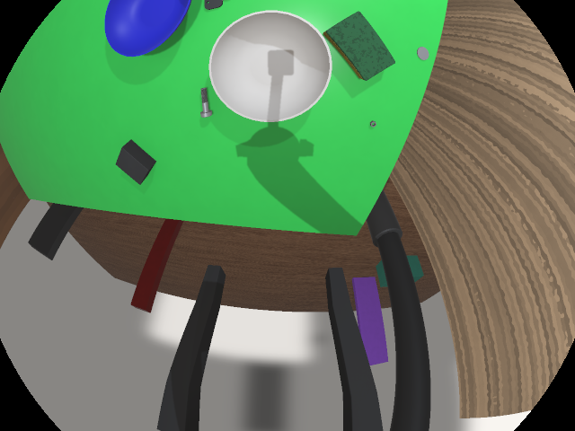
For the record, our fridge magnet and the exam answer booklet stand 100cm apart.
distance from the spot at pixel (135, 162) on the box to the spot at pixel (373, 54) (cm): 44.5
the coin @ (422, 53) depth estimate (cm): 17.2
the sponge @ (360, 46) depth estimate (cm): 17
